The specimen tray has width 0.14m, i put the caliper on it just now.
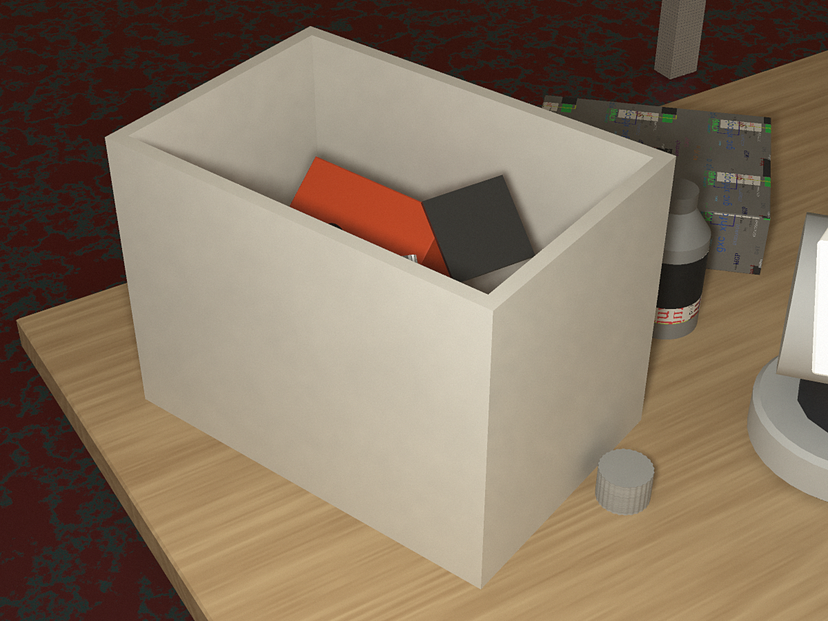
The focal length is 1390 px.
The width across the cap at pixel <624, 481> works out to 0.036m.
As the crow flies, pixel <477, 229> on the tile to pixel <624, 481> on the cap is 0.194m.
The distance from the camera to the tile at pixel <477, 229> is 0.88m.
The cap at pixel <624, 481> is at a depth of 0.913m.
